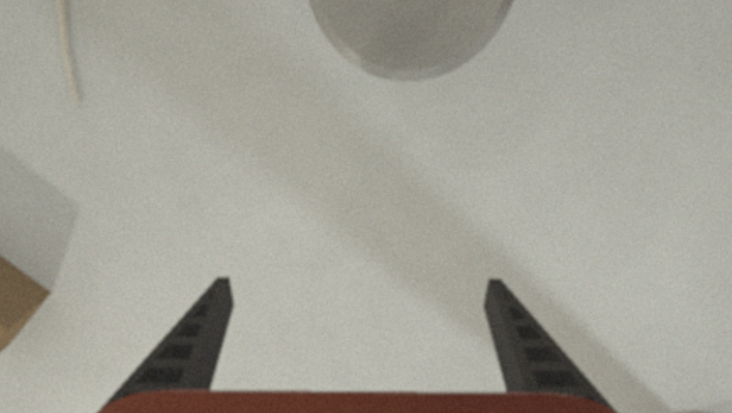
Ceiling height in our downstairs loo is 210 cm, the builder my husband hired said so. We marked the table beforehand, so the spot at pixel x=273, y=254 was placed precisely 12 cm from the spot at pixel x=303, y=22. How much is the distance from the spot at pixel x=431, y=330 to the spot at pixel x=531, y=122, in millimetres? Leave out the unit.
126
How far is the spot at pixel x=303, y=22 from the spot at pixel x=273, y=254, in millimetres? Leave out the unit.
120
